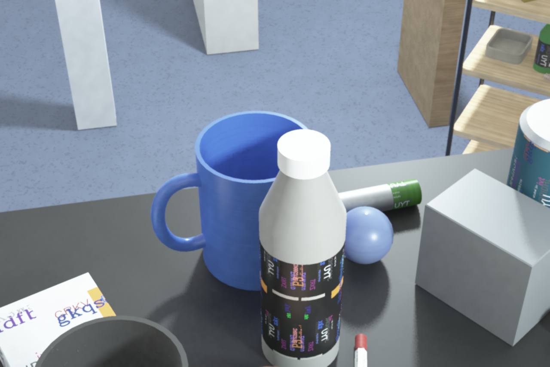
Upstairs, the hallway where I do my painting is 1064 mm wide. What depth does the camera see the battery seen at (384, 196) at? 713 mm
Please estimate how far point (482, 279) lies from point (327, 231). 141 mm
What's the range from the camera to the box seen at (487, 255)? 593 mm
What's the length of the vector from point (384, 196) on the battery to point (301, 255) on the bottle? 198 mm
